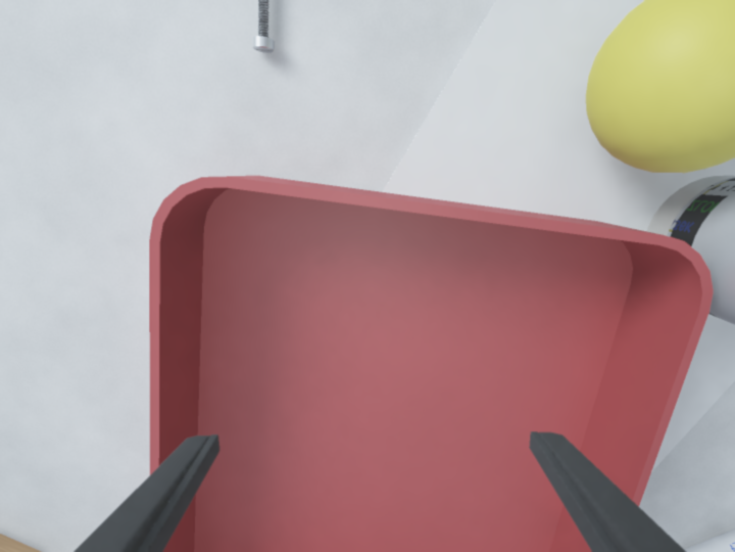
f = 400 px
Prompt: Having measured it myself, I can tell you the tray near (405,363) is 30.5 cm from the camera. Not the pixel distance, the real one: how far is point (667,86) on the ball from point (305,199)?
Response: 20.4 cm

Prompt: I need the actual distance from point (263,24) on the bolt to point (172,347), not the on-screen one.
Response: 20.7 cm

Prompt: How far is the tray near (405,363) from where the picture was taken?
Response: 30.5 cm

